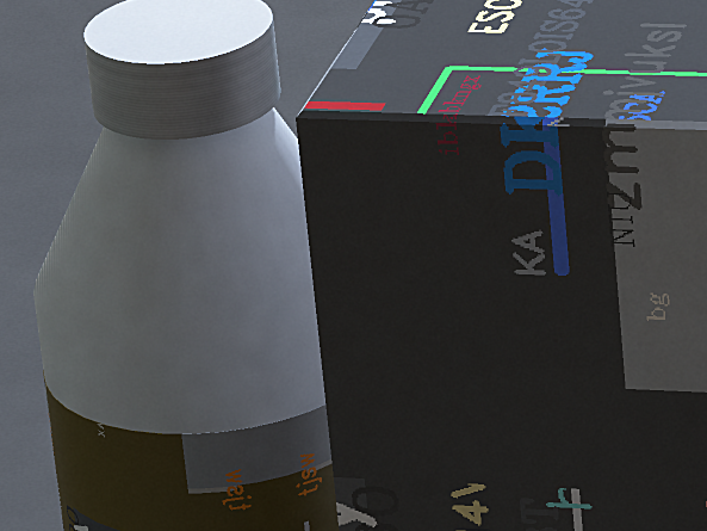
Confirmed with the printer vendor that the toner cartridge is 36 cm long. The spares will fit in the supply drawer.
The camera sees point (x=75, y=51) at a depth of 118 cm.
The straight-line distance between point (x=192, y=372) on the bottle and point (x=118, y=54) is 5 cm.
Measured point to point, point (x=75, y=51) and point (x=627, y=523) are 51 cm apart.
